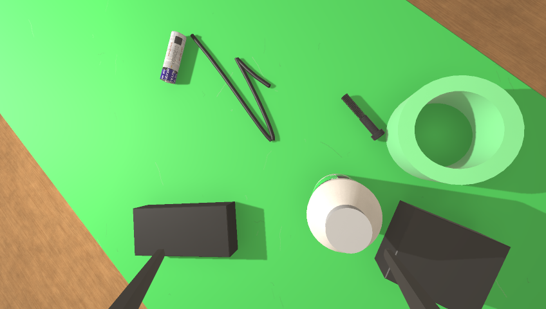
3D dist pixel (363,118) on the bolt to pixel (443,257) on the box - 16.2 cm
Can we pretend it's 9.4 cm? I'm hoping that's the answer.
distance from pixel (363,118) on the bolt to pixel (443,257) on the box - 16.2 cm
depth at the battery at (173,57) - 33.1 cm
